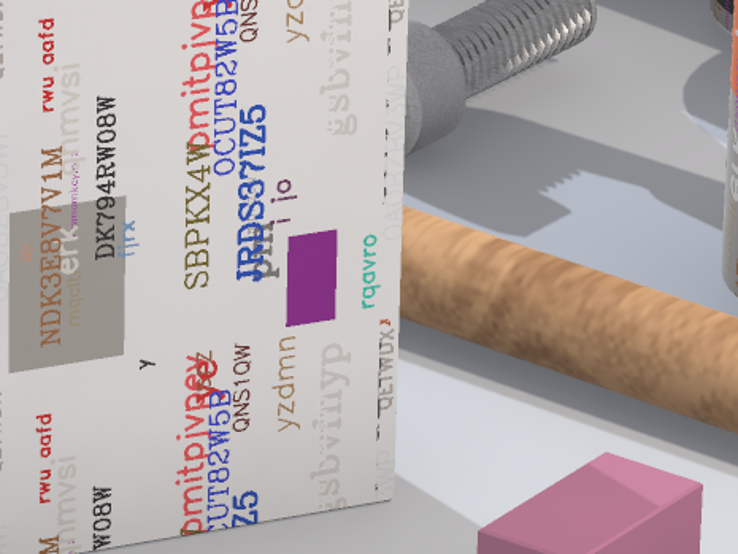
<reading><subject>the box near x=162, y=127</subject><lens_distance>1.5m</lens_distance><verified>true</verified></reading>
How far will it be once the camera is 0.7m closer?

0.8m

